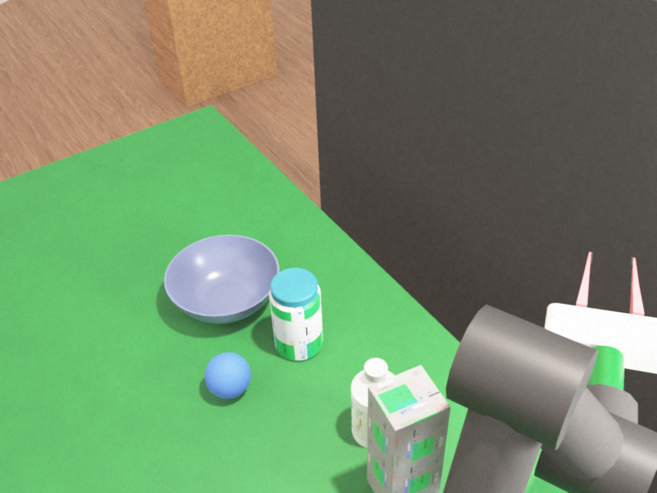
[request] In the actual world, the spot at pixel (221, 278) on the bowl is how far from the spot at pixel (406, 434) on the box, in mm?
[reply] ~547 mm
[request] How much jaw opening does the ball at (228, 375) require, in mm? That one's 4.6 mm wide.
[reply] It looks closer to 65 mm, so I'd double-check that 4.6 mm.
